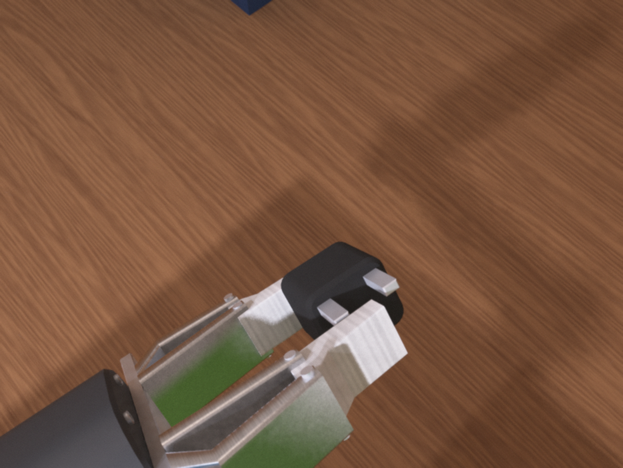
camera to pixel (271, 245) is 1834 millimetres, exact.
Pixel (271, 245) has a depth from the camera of 1834 millimetres.
